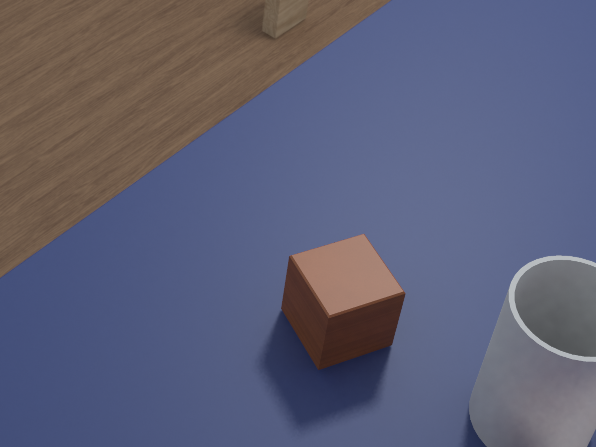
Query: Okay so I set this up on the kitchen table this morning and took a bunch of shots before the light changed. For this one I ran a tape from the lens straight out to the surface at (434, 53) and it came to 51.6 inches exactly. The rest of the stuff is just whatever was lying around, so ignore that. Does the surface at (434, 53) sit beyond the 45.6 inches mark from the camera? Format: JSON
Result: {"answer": true}
